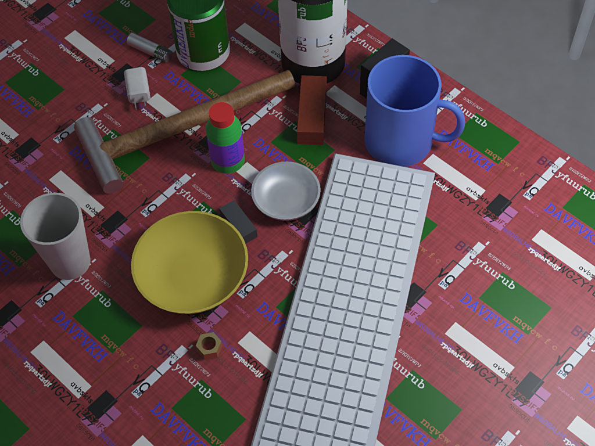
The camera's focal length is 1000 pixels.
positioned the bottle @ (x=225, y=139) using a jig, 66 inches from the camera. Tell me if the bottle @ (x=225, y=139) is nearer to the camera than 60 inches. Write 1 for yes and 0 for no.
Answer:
0
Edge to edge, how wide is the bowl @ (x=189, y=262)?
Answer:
about 7 inches
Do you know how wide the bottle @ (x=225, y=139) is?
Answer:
about 2 inches
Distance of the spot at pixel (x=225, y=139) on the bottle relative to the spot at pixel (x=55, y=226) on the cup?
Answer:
about 12 inches
